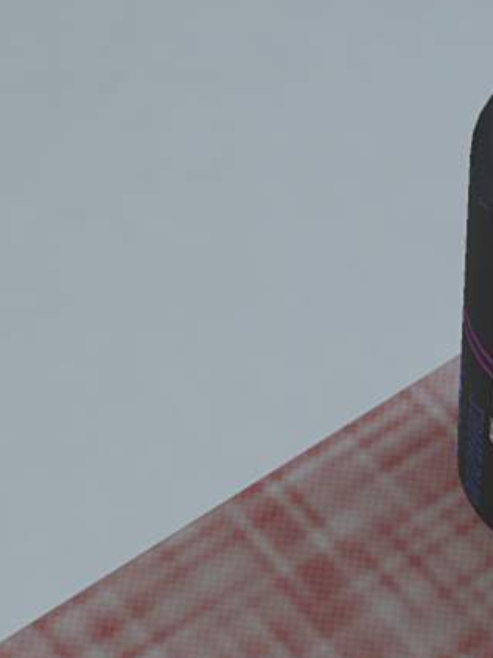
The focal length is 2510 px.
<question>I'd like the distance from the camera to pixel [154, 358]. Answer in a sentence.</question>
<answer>Pixel [154, 358] has a depth from the camera of 1844 millimeters.</answer>
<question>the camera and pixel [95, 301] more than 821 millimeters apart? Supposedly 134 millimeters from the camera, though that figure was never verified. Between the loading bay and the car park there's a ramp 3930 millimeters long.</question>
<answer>yes</answer>
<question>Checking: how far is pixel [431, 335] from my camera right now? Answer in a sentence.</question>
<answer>The distance between the lens and pixel [431, 335] is 1847 millimeters.</answer>
